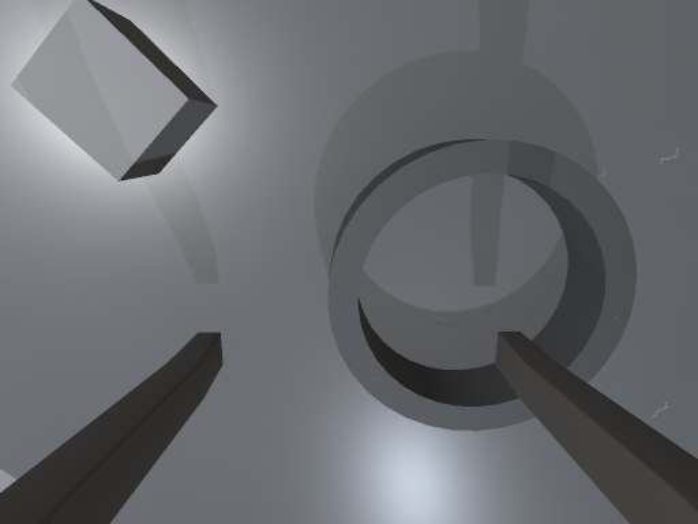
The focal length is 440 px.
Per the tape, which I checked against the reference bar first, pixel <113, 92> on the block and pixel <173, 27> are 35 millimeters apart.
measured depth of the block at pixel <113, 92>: 115 millimeters
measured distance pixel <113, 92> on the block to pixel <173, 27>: 35 millimeters
